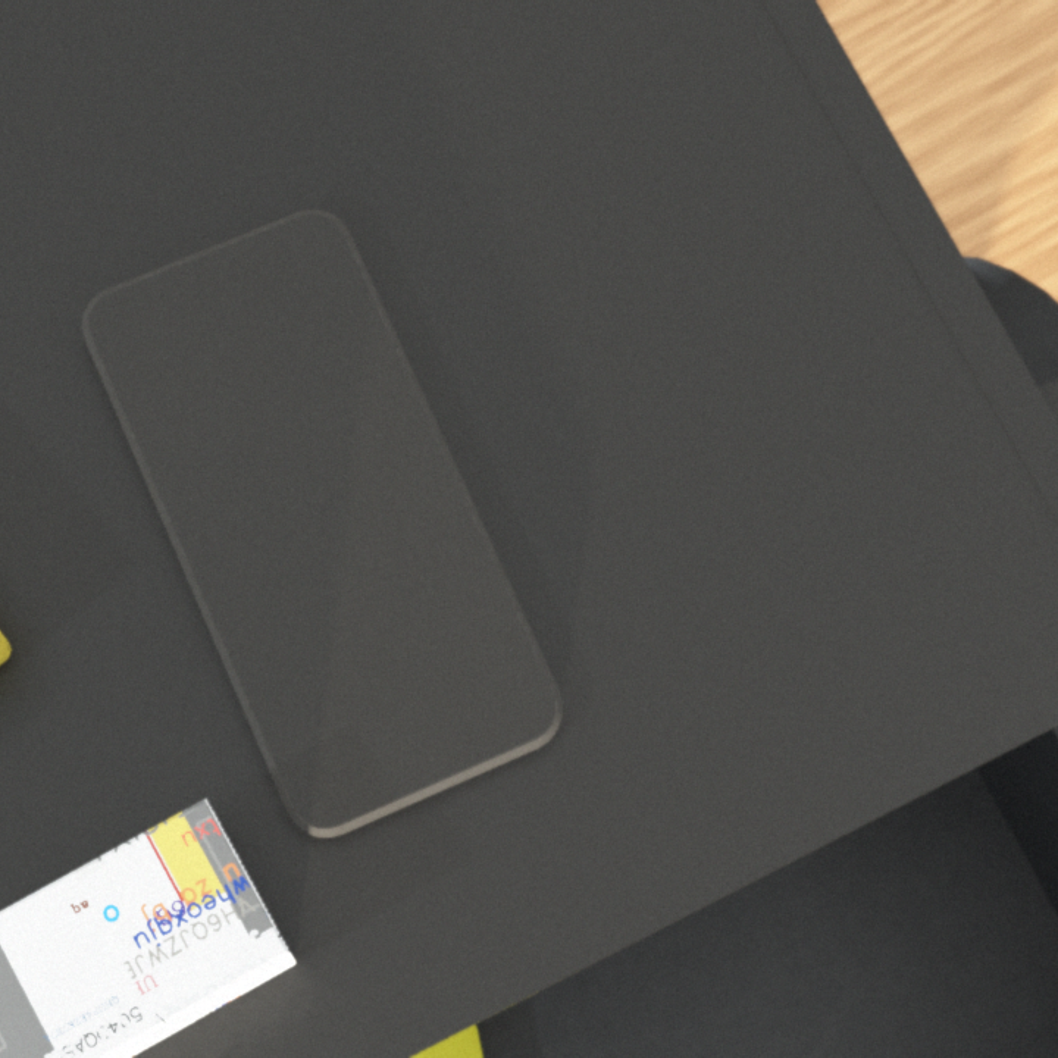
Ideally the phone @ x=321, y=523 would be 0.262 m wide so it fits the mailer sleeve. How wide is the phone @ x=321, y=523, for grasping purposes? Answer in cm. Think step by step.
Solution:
Depth: about 64.5 cm
Endpoints: (186, 578), (454, 463)
Apparent size = sqrt((454 - 186)^2 + (578 - 463)^2) = 292 px
Focal length: about 2480 px
Physical size = depth * apparent size / focal length = 64.5 * 292 / 2480 = 7.6 cm
